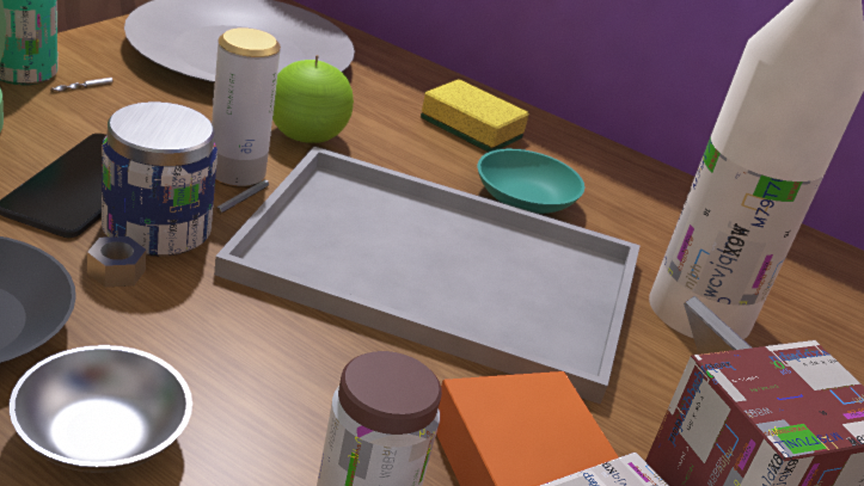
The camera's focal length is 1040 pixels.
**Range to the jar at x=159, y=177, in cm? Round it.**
79cm

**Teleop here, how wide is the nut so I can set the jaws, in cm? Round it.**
4cm

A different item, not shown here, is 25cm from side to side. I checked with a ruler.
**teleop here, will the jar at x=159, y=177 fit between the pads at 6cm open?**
no

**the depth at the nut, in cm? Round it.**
79cm

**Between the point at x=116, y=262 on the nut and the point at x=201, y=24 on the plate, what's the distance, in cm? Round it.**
52cm

